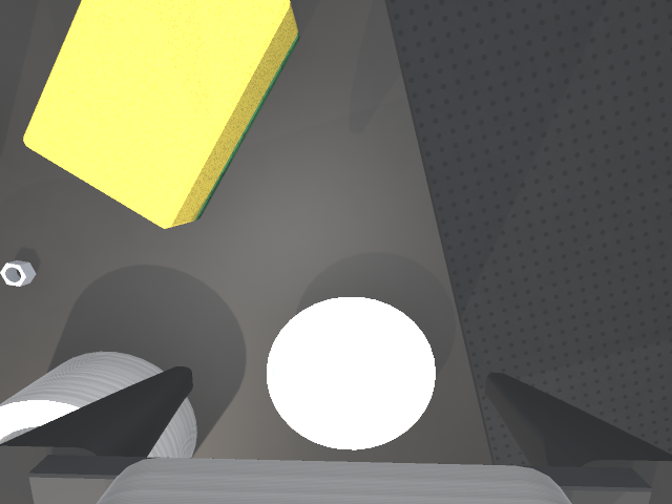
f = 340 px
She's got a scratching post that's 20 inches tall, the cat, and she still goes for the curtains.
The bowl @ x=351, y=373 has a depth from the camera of 8 inches.
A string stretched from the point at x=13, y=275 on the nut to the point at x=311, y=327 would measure 7 inches.
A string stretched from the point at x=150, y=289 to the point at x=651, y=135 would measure 47 inches.
